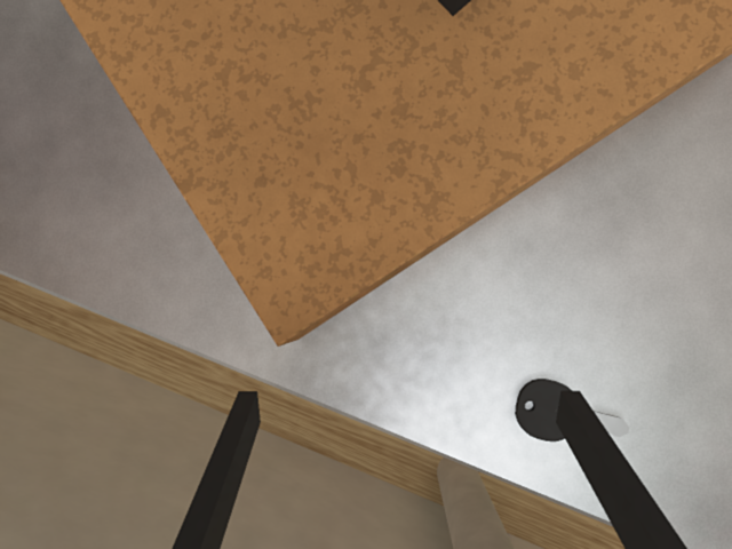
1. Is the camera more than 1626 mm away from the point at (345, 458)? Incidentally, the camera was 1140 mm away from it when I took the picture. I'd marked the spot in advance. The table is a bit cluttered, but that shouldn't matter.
no
